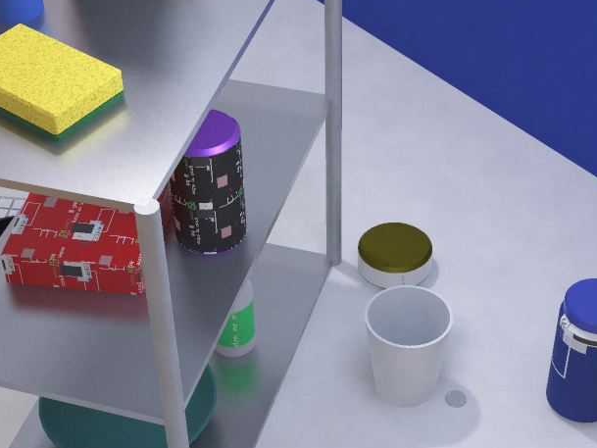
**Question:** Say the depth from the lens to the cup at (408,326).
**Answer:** 53.8 inches

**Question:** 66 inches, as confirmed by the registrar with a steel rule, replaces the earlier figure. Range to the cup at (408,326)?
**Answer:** 66 inches

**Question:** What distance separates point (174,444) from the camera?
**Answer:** 50.4 inches

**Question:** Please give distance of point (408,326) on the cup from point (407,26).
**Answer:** 27.9 inches

